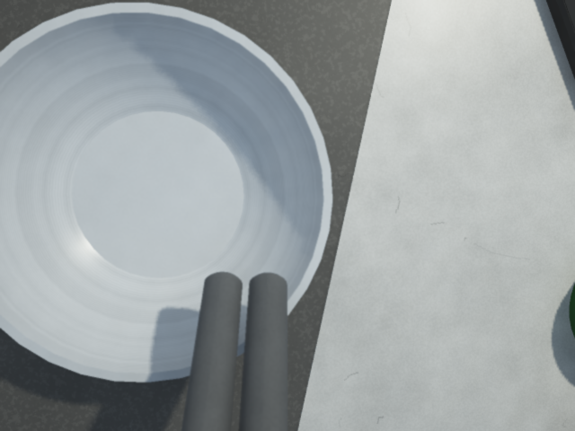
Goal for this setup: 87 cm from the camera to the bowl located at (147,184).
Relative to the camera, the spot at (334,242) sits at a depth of 19 cm.
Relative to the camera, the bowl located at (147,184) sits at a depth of 17 cm.
